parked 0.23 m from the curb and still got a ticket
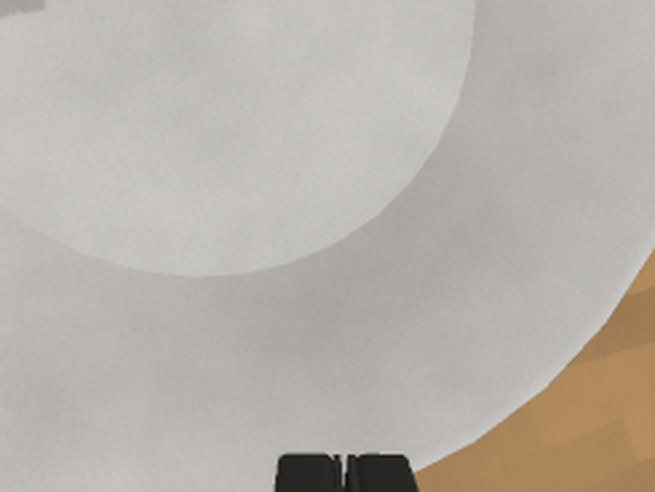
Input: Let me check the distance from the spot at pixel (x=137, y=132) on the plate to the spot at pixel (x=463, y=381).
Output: 0.086 m
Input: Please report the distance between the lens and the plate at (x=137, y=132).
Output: 0.176 m
